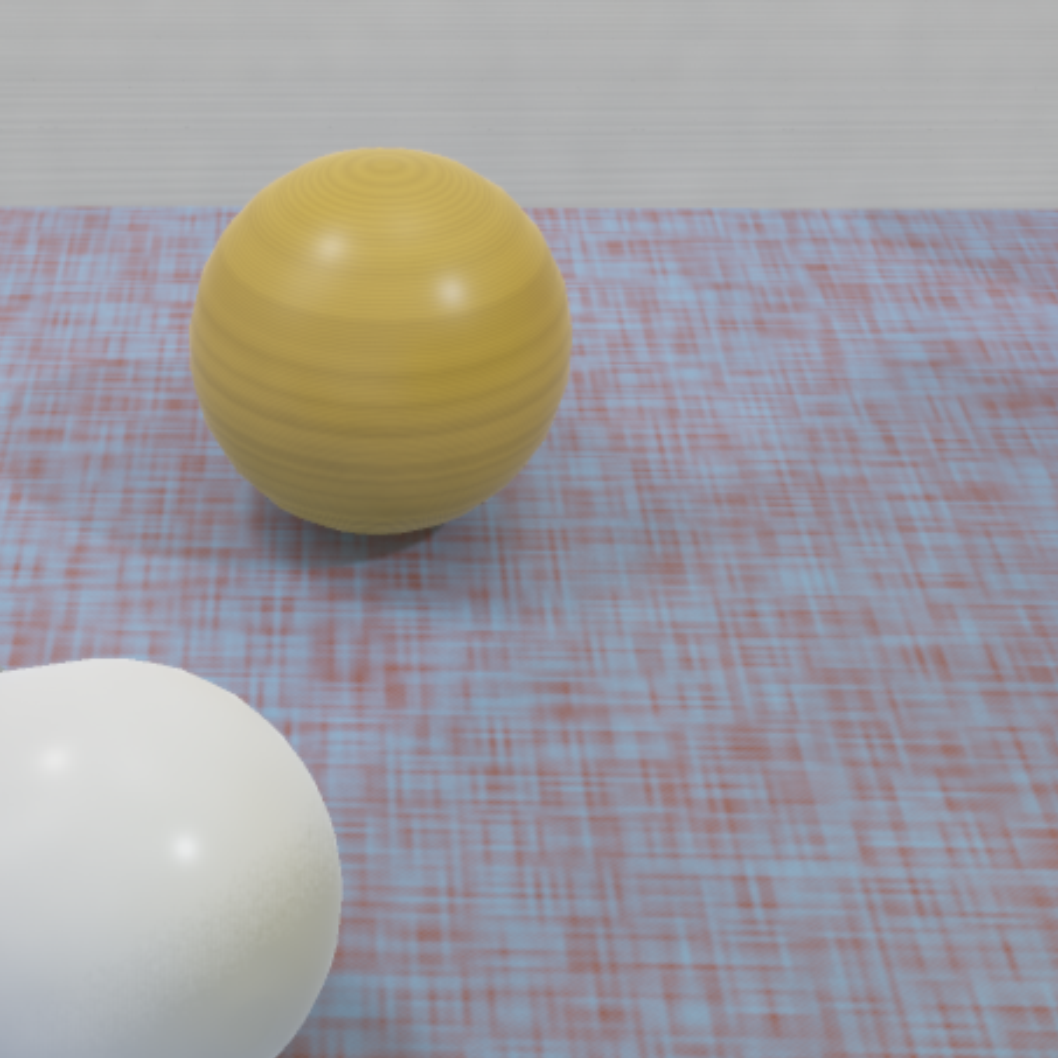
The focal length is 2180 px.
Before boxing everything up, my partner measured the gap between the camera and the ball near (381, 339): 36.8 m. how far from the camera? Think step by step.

36.8 m can't be right, so I'll go by the picture.
Real size ≈ 6.4 cm
Edges: (190, 340), (571, 340)
Size in the image = 571 − 190 = 381 px
Depth = focal length × real size / size in the image = 2180 × 6.4 / 381 = 36.6 cm
